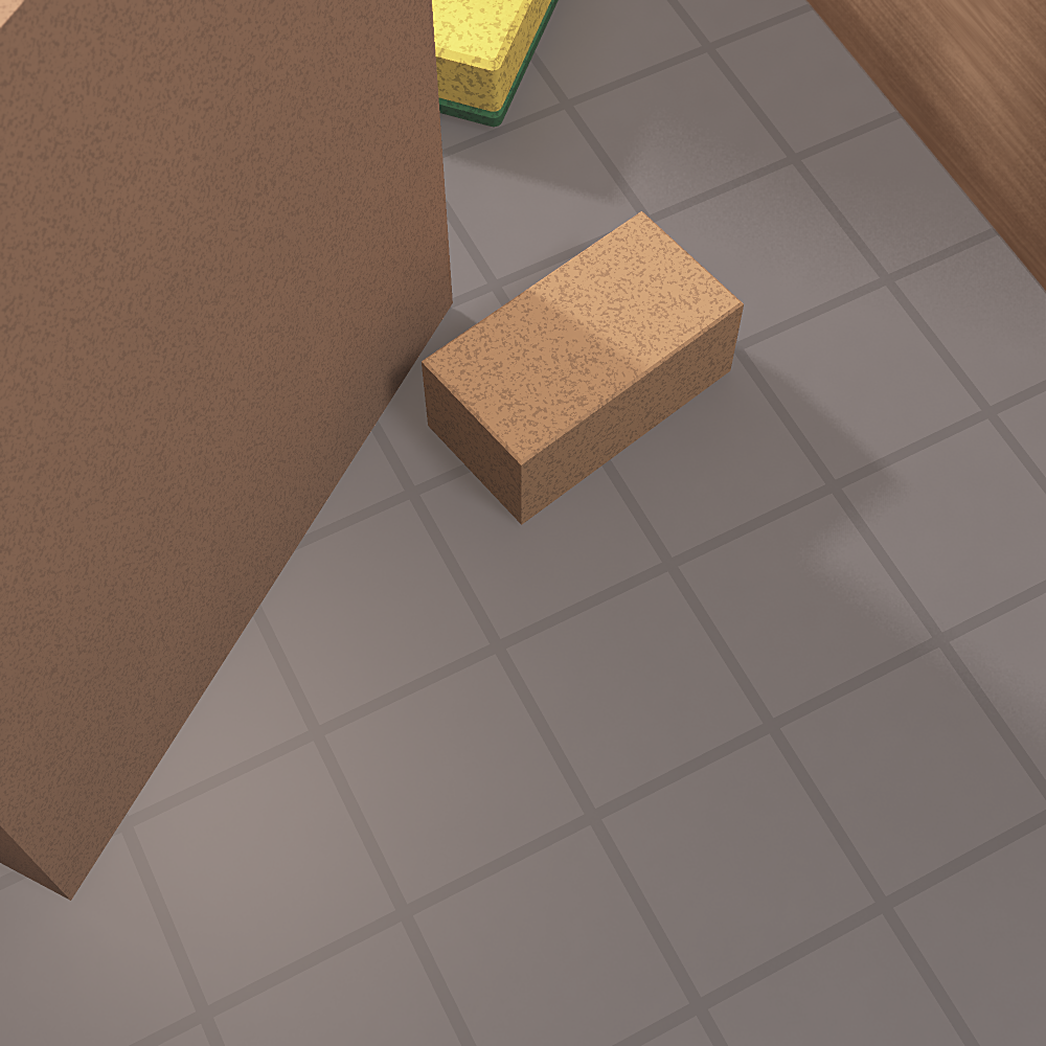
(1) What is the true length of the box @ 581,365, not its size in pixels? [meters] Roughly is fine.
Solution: about 0.09 m
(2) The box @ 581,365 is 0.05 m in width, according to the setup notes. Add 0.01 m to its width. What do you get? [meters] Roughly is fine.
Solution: 0.06 m
